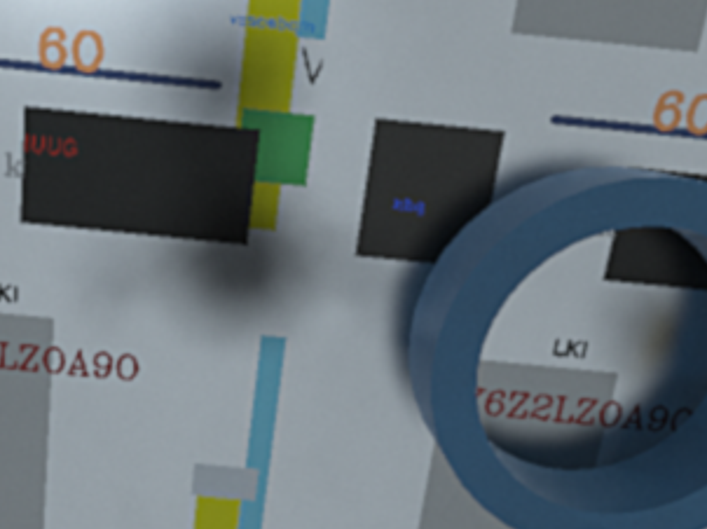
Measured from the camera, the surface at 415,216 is 0.219 m away.
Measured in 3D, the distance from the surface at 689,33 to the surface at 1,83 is 0.174 m.
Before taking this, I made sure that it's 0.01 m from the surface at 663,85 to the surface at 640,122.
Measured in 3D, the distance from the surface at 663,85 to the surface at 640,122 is 0.01 m.
